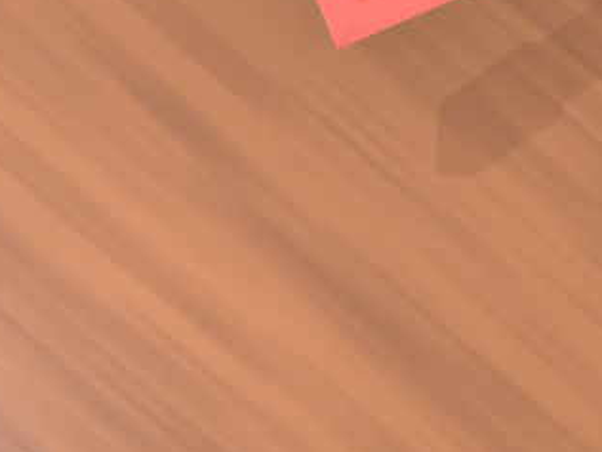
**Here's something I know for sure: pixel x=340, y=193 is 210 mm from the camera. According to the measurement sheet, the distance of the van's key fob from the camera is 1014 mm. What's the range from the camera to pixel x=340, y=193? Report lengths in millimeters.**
210 mm

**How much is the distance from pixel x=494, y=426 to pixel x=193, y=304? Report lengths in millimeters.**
71 mm

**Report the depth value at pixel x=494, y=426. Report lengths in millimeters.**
214 mm

